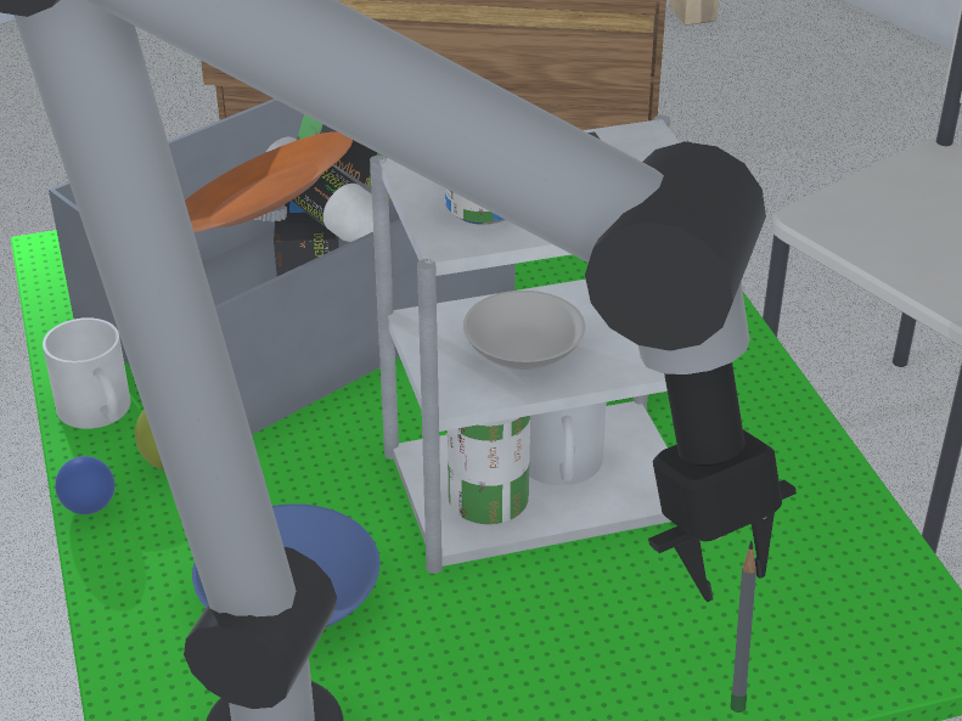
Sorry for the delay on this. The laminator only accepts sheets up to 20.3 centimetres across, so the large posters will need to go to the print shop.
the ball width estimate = 5.5 centimetres.
